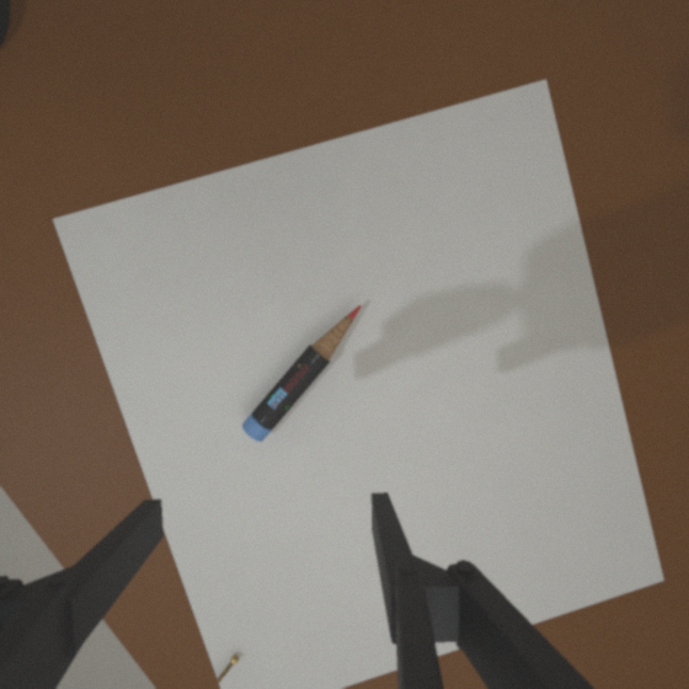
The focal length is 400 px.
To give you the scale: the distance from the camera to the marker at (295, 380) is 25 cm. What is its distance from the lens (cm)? It's 25 cm away.
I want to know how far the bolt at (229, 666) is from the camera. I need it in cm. That's 27.6 cm.
